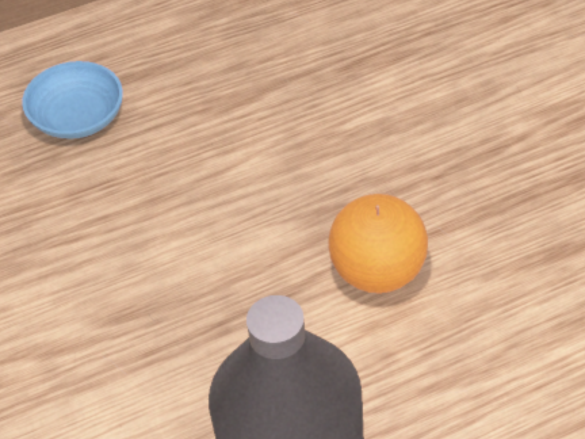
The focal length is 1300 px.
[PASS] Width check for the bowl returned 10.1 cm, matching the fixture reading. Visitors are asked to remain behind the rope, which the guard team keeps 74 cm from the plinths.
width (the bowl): 10.1 cm.
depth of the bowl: 139.7 cm.
